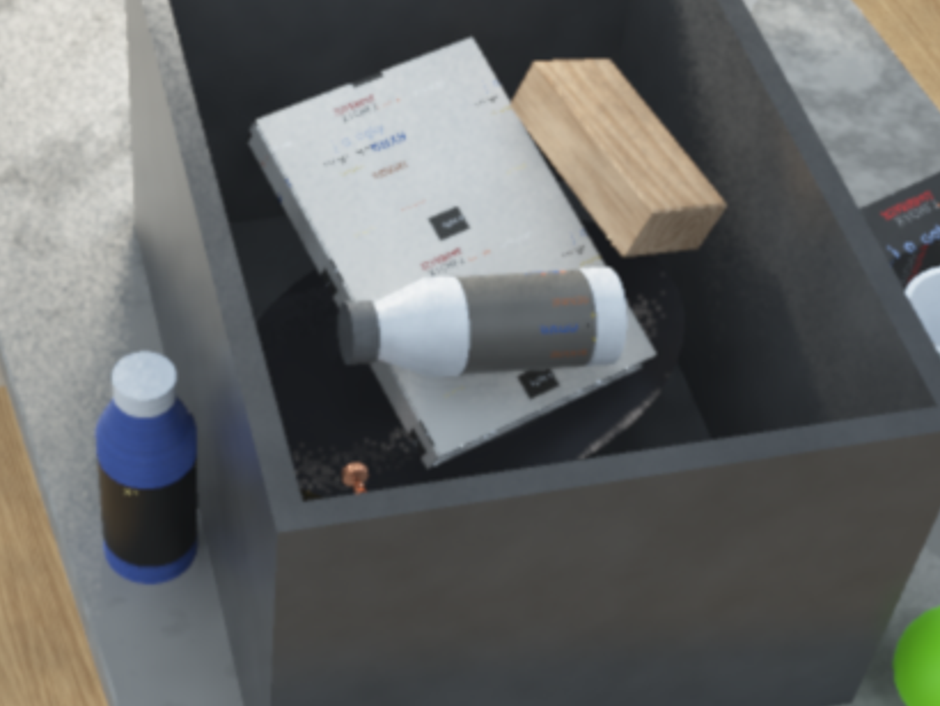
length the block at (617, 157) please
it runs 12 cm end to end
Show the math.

Actual size: about 12.0 cm (given)
So the length is 12.0 cm.
